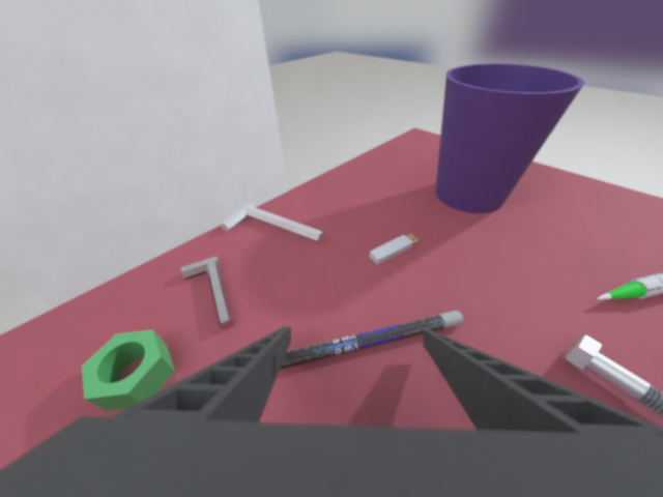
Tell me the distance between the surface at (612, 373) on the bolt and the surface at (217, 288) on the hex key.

Approximately 21.3 cm.

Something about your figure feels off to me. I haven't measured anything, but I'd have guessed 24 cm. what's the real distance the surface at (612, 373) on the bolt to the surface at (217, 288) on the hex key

The distance is about 21.3 cm.

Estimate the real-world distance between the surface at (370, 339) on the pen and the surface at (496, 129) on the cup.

15.9 cm

